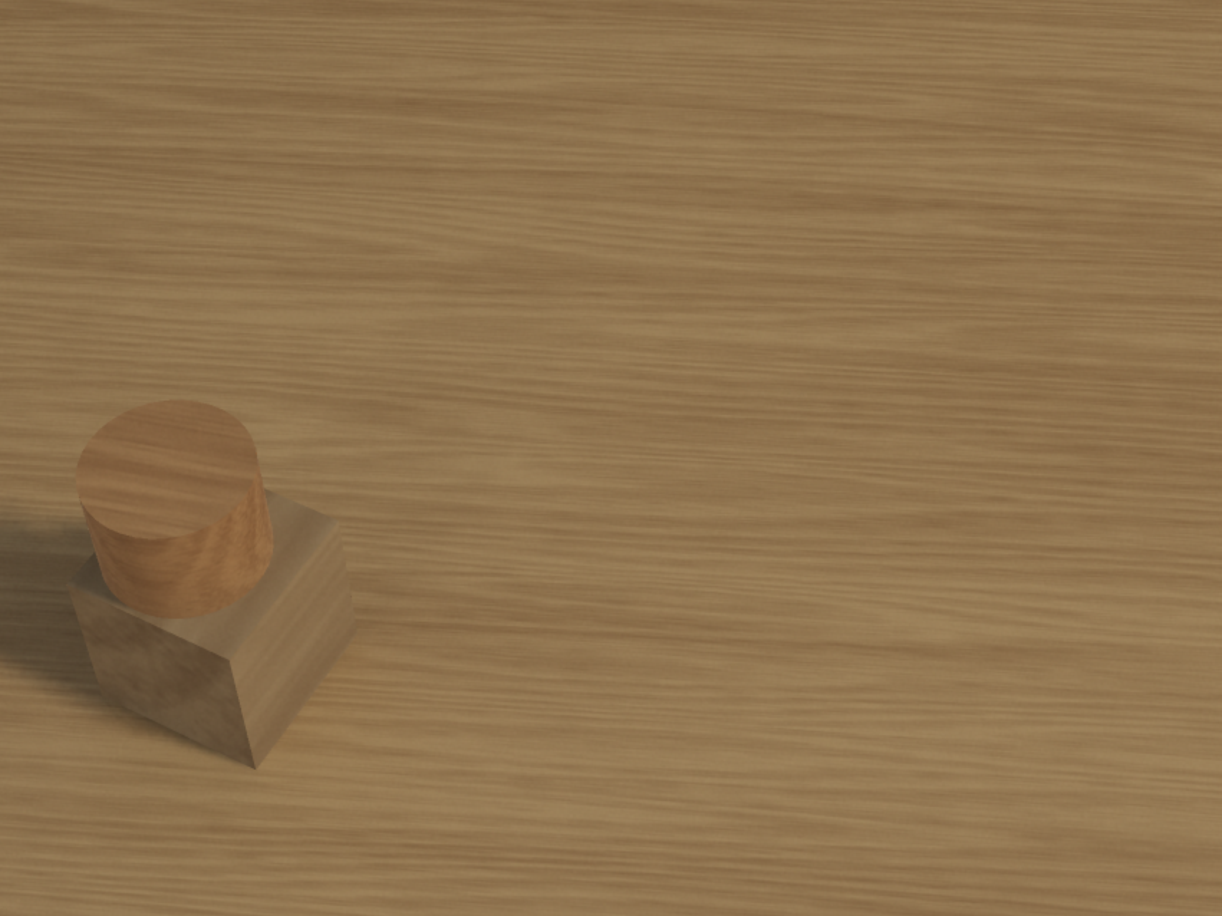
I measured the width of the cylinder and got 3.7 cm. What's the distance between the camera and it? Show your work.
Physical size: about 3.7 cm (given)
Endpoints: (90, 530), (263, 487)
Size in the image = sqrt((263 - 90)^2 + (530 - 487)^2) = 178 px
Focal length: about 2400 px
Depth = focal length * physical size / size in the image = 2400 * 3.7 / 178 = 49.9 cm
